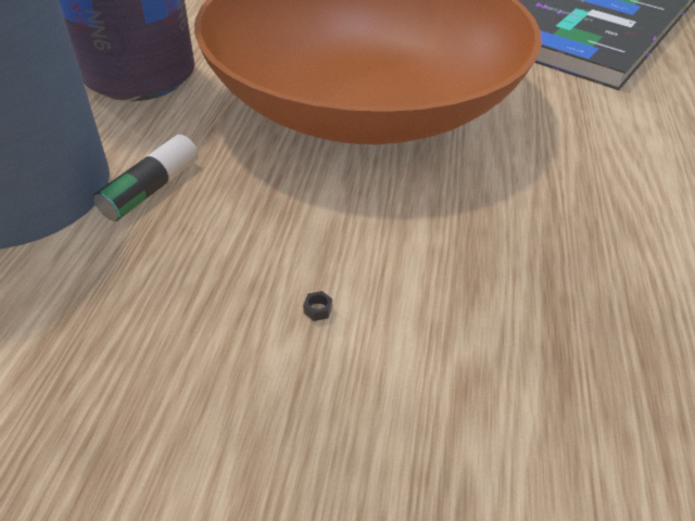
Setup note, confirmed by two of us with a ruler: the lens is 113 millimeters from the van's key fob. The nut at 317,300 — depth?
230 millimeters.
